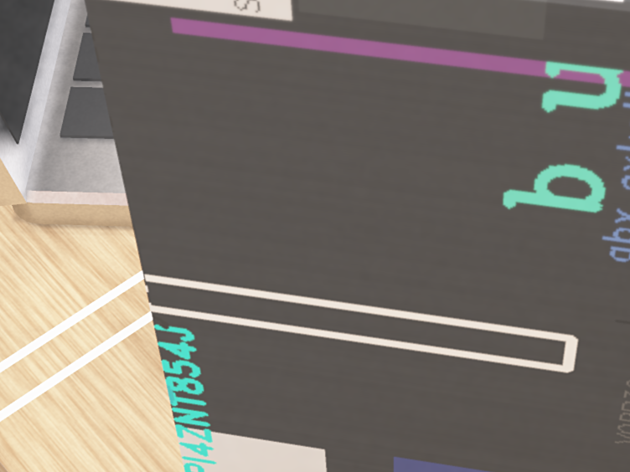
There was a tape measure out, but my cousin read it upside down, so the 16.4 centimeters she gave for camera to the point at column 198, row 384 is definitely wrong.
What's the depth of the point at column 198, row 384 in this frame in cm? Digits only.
28.2

